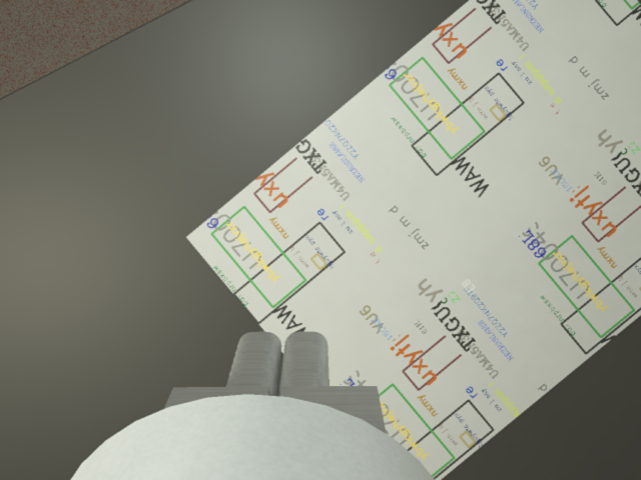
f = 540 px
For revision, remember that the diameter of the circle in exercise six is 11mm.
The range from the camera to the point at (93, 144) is 326mm.
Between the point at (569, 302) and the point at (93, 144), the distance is 301mm.
